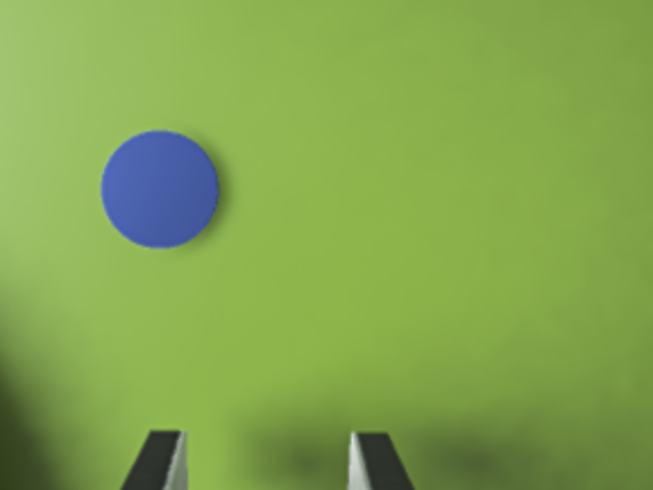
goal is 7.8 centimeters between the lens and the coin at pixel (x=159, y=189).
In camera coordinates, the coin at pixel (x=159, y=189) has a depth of 14.3 centimeters.
